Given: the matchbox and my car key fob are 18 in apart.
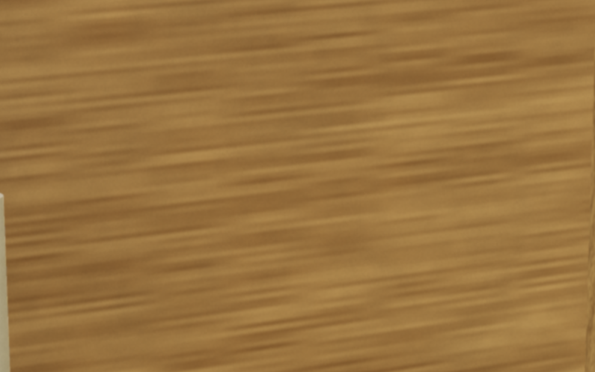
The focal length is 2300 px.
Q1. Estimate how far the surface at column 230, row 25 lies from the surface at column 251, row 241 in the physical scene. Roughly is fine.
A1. 3 in

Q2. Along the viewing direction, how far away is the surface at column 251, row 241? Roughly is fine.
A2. 32 in

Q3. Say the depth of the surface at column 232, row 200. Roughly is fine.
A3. 32 in

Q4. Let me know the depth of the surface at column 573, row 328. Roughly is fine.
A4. 35 in

